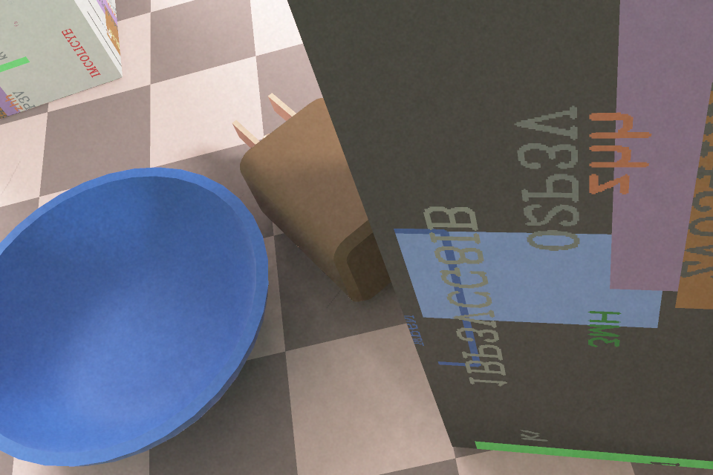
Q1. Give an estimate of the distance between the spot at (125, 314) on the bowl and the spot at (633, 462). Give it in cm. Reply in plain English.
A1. A straight line from the spot at (125, 314) on the bowl to the spot at (633, 462) would be 13.3 cm long.

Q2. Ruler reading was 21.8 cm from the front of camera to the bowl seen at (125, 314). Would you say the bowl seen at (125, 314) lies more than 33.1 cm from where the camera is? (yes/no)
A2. no

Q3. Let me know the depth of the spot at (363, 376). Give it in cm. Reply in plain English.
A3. The distance between the lens and the spot at (363, 376) is 19.8 cm.

